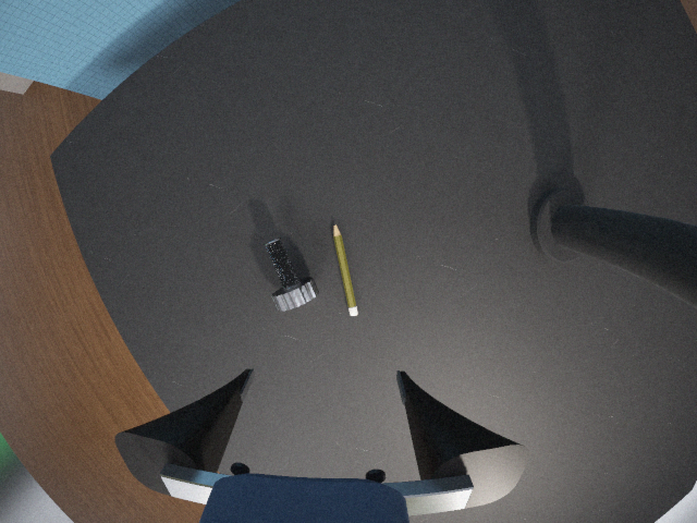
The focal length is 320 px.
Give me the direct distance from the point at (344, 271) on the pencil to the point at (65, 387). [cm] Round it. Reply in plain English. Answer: Around 231 cm, point to point.
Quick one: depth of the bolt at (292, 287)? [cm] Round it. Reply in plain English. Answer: Somewhere near 33 cm.
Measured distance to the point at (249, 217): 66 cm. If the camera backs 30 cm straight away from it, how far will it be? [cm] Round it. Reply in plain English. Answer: Going by the figure you gave, it's 96 cm.
